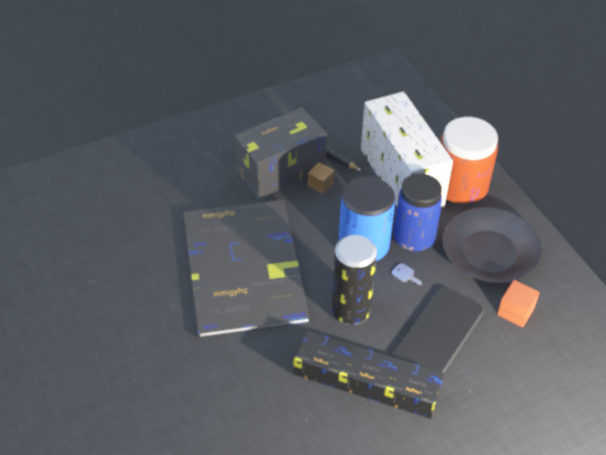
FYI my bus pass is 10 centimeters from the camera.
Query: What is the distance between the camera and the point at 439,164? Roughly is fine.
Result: 134 centimeters
